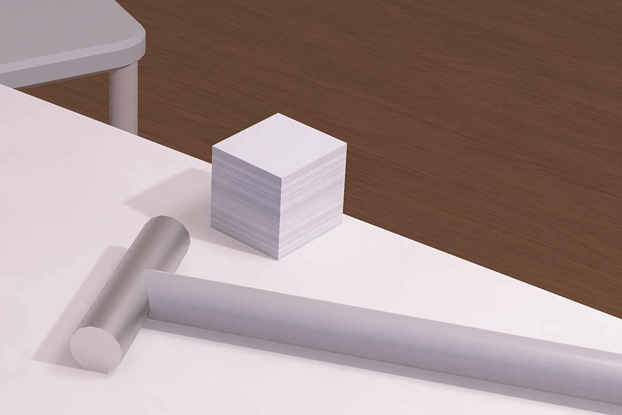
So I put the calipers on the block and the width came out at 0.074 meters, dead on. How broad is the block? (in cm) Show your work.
Real size ≈ 7.4 cm (from the question)
There's nothing to calculate: the width is 7.4 cm.
